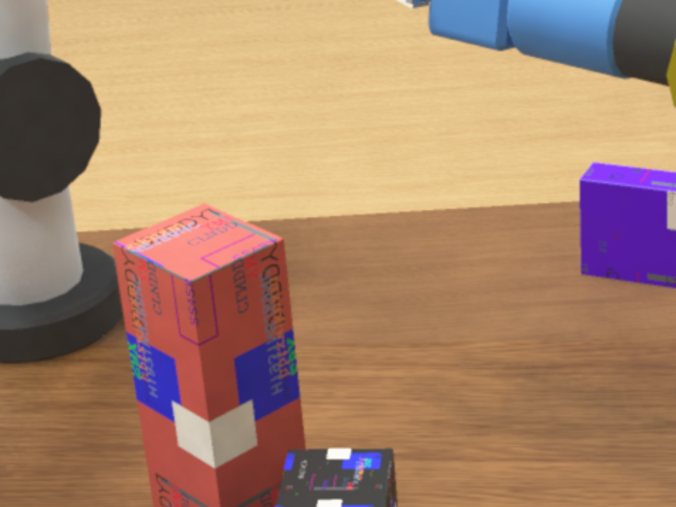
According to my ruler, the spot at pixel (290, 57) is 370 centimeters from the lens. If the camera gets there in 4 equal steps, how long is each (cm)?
92.5
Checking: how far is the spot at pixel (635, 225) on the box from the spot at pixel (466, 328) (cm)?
14.9
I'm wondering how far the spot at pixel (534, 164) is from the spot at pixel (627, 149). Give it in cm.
17.6
